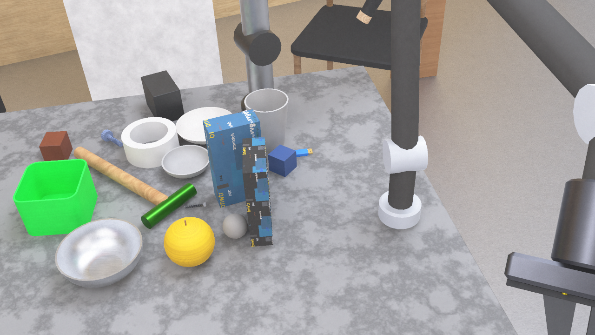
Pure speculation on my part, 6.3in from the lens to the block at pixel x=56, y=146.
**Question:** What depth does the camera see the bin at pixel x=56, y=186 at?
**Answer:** 44.1in.

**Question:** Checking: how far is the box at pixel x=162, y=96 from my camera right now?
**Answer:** 49.9in.

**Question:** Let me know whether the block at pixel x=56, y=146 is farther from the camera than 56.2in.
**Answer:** Nope.

